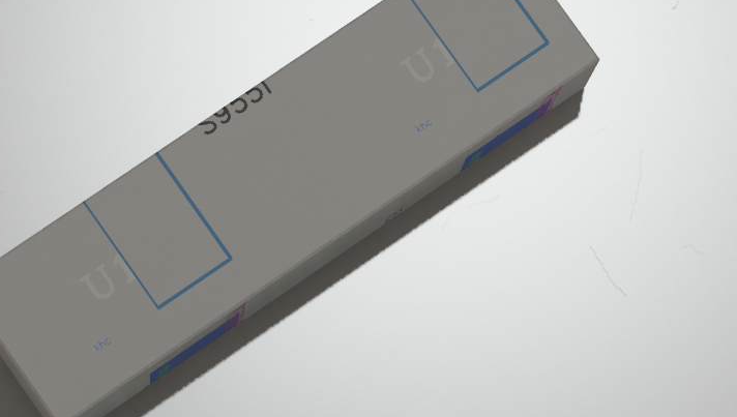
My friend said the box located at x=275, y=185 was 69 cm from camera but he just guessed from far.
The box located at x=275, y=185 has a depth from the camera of 100.6 cm.
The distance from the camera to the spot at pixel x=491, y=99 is 101.5 cm.
